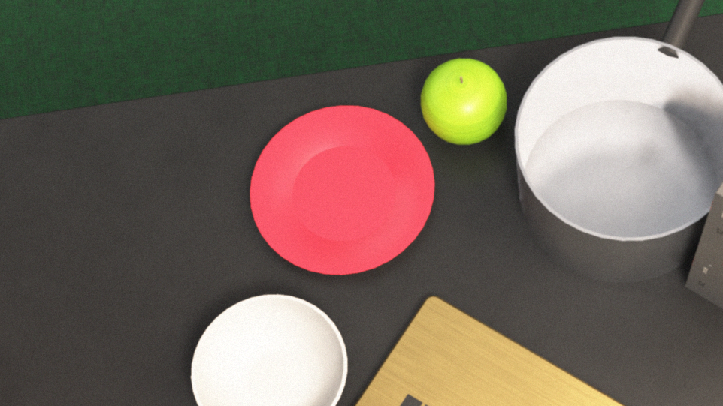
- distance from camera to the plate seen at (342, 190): 1.28 metres
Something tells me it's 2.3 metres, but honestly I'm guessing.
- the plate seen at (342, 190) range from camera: 1.28 metres
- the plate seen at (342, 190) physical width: 0.18 metres
